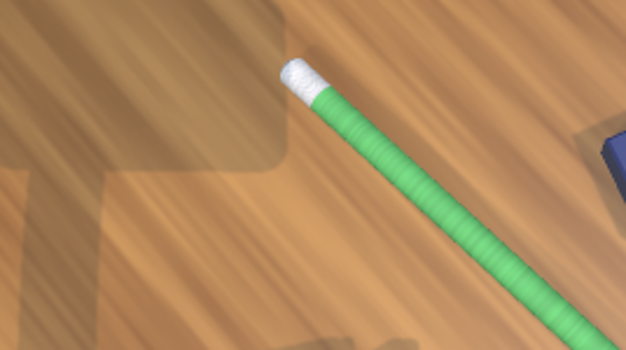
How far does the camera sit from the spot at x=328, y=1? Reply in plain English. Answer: The distance from the camera to the spot at x=328, y=1 is 20.2 cm.
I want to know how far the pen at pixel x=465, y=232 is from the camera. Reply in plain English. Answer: The distance between the lens and the pen at pixel x=465, y=232 is 17.6 cm.
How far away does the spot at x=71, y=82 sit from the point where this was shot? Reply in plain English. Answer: In camera coordinates, the spot at x=71, y=82 has a depth of 21.6 cm.
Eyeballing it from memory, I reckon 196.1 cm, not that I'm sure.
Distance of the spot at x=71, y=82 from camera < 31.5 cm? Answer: yes
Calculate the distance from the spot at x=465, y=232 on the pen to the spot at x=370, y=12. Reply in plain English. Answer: Going straight from the spot at x=465, y=232 on the pen to the spot at x=370, y=12 covers 5.9 cm.
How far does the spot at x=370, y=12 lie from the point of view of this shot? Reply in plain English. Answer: The spot at x=370, y=12 is at a depth of 19.9 cm.
